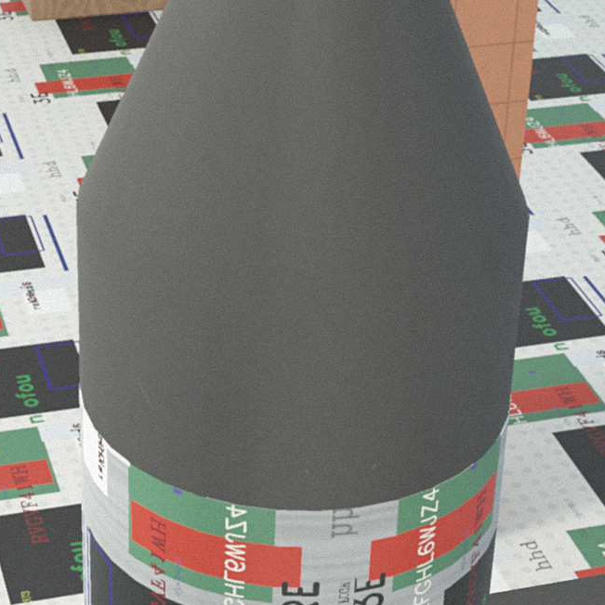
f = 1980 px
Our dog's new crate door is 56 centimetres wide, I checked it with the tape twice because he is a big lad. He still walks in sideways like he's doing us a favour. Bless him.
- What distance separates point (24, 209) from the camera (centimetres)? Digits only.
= 239.6
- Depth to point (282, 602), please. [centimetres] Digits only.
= 32.8
